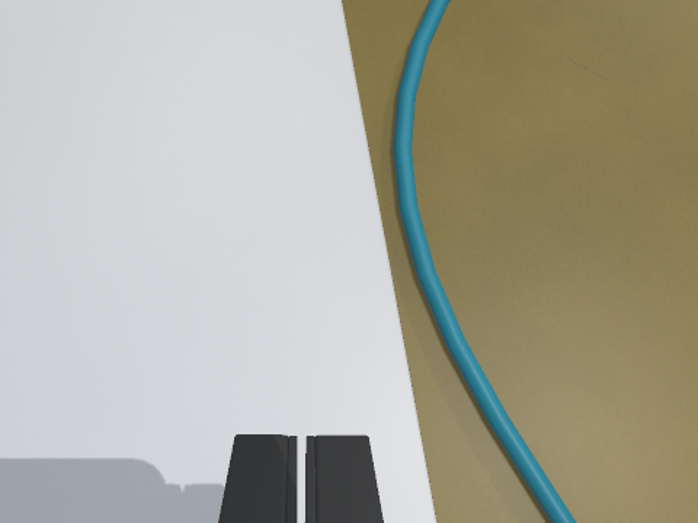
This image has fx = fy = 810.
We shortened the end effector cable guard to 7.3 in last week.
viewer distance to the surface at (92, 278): 6.7 in.
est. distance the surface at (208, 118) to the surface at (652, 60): 4 in.
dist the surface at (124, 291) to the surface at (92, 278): 0.3 in.
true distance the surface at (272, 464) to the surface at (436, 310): 3.4 in.
